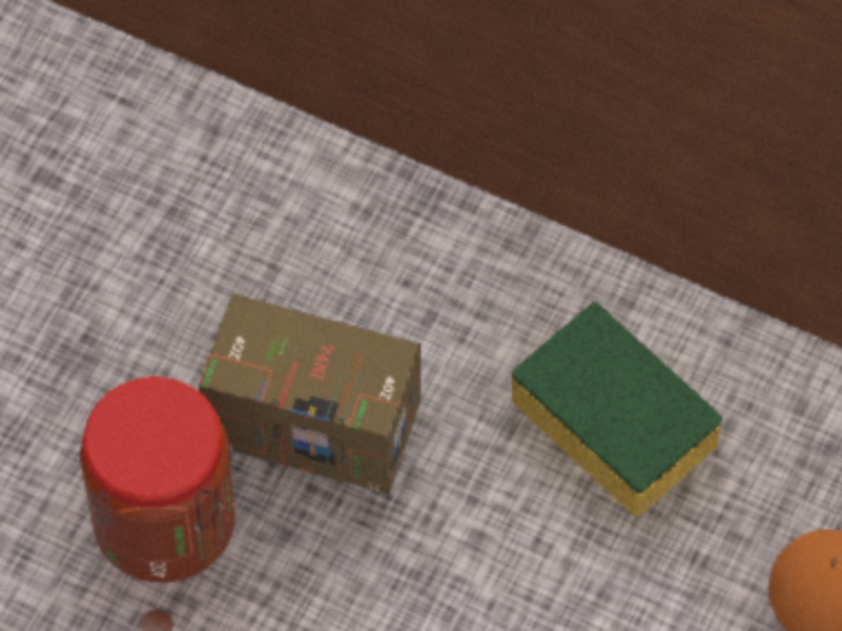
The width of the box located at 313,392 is 0.12 meters.
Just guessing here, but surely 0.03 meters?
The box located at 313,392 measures 0.12 meters across.
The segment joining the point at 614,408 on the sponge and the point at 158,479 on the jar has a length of 0.29 meters.
